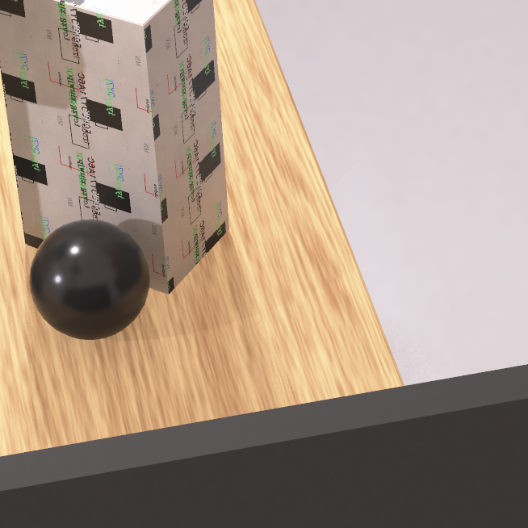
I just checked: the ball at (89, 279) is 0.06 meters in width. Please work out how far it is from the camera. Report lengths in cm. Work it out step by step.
Physical span ≈ 6.0 cm, as given
Edge pixels: (29, 279), (148, 279)
Apparent span = 148 − 29 = 119 px
Focal length ≈ 2320 px
Distance = focal length × physical span ÷ apparent span = 2320 × 6.0 ÷ 119 = 117.0 cm
